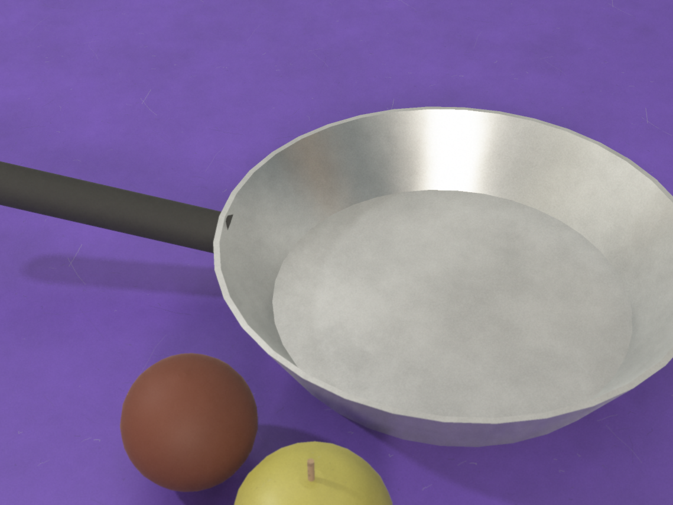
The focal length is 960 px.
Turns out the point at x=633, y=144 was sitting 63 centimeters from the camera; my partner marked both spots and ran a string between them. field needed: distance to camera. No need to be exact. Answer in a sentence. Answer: That's 63 centimeters.
